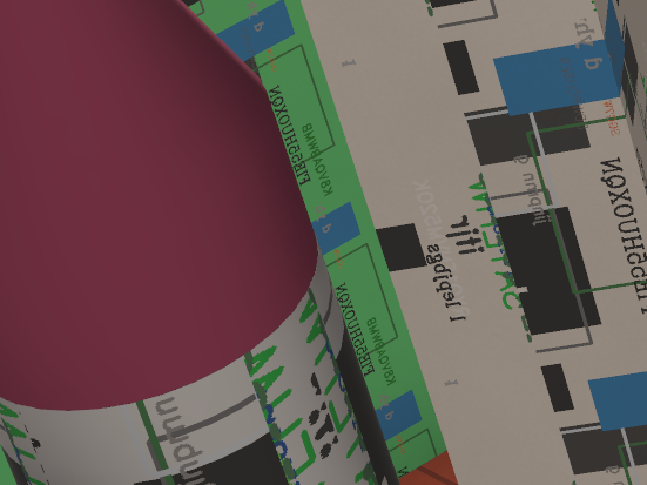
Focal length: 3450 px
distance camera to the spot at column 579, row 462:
70 cm
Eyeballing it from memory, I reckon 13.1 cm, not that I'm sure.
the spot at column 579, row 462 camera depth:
70 cm
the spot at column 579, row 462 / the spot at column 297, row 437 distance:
5.7 cm
